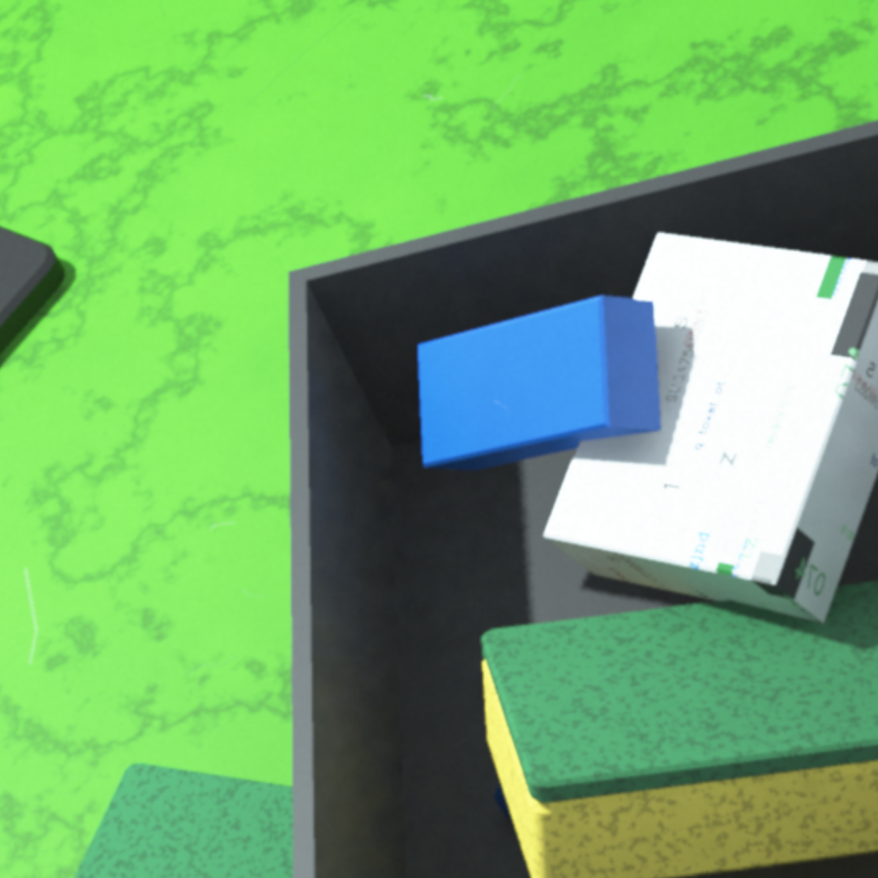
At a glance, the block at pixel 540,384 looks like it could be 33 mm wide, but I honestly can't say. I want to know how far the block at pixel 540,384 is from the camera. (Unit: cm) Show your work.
Physical size ≈ 3.5 cm
Edges: (524, 318), (553, 452)
Size in the image = √((553 - 524)² + (452 - 318)²) = 137 px
Focal length ≈ 3550 px
Distance = focal length · physical size / size in the image = 3550 · 3.5 / 137 = 90.7 cm
